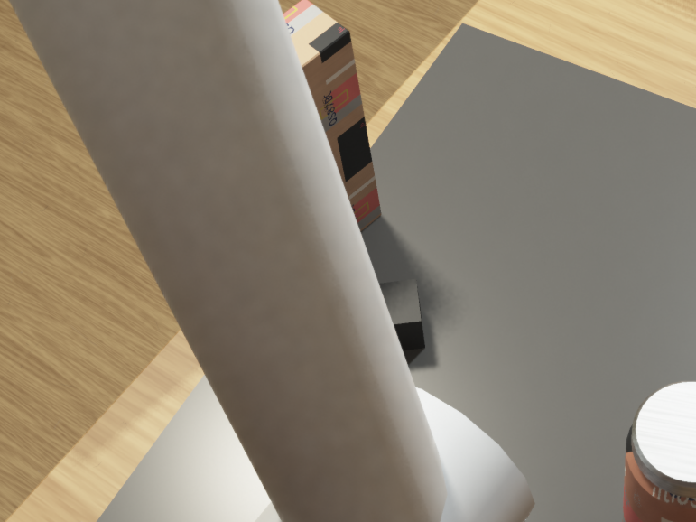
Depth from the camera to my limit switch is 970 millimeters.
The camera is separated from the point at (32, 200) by 2097 millimeters.
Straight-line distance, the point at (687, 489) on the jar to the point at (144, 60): 401 millimeters.
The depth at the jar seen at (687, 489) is 791 millimeters.
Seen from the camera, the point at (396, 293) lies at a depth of 1005 millimeters.
